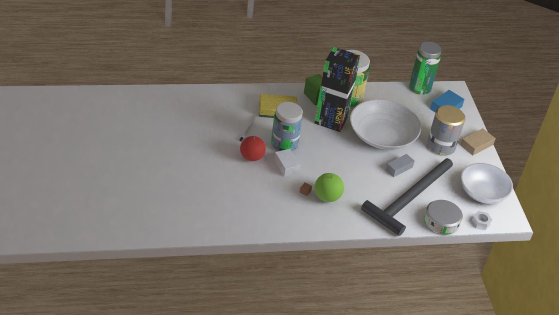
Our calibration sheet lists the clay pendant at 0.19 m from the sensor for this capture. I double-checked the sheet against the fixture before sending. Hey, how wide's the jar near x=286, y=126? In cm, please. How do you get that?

Depth ≈ 218.9 cm
Endpoints: (273, 124), (300, 129)
Apparent size = √((300 - 273)² + (129 - 124)²) = 27 px
Focal length ≈ 910 px
True size = depth × apparent size / focal length = 218.9 × 27 / 910 = 6.5 cm
